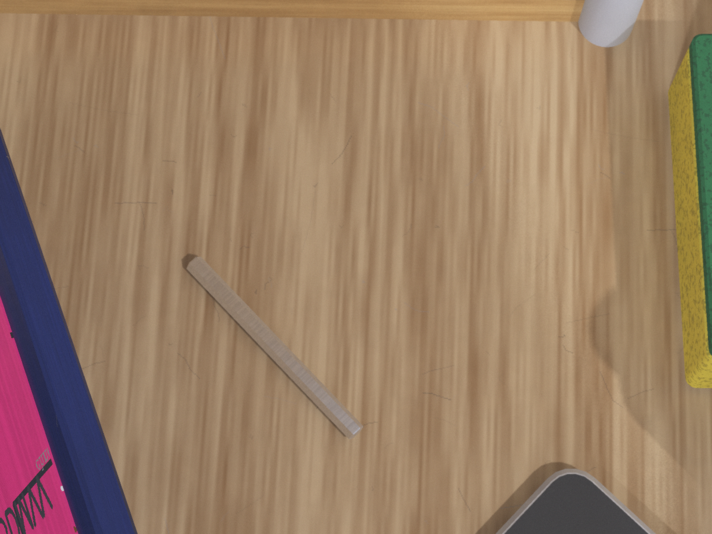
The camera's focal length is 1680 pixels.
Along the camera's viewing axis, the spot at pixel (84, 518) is 31.6 cm out.
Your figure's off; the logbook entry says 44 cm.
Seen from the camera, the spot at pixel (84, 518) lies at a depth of 44 cm.
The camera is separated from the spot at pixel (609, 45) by 78.9 cm.
